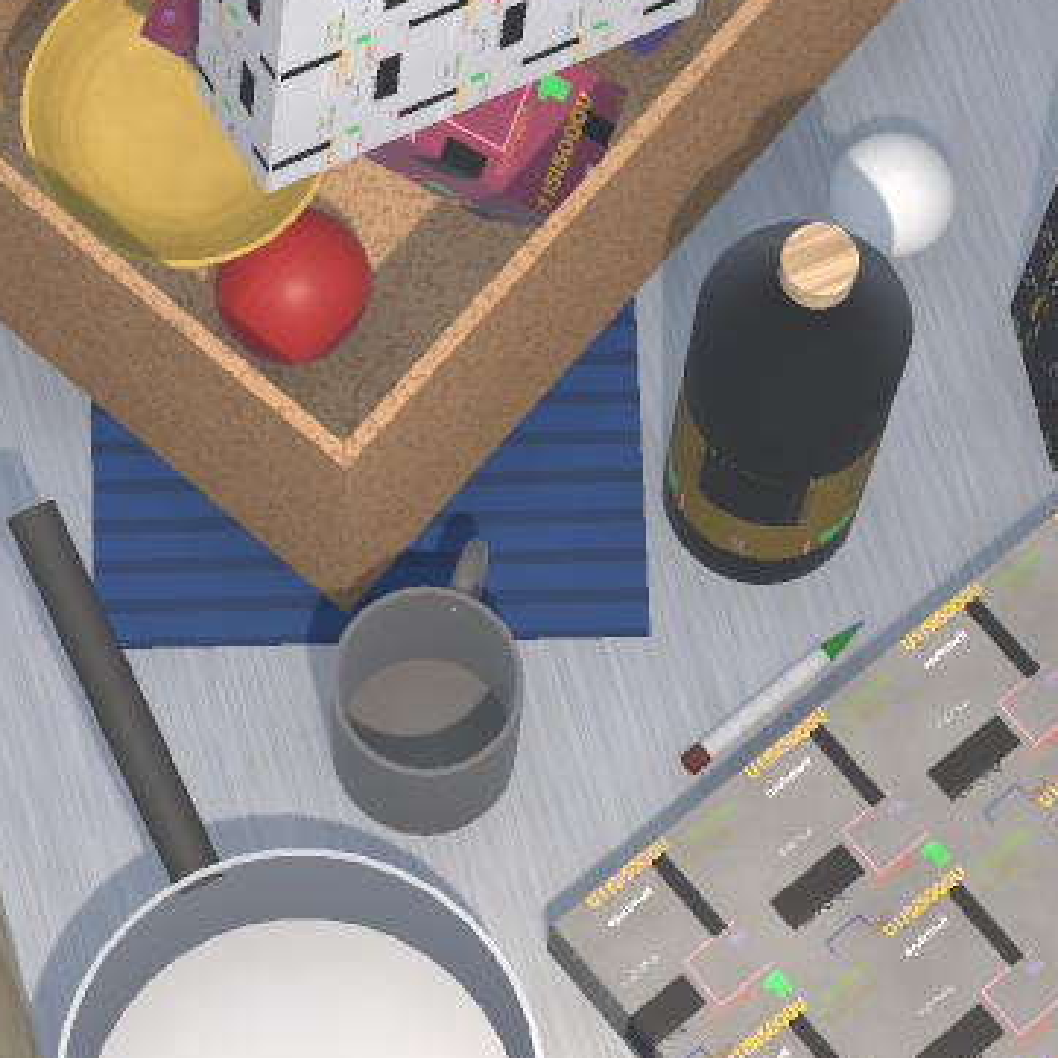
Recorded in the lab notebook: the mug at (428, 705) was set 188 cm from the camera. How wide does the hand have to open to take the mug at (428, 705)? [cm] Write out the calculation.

Depth ≈ 188.0 cm, as given
Edge pixels: (331, 688), (521, 688)
Size in the image = 521 - 331 = 190 px
Focal length ≈ 5020 px
Physical size = depth × size in the image / focal length = 188.0 × 190 / 5020 = 7.1 cm
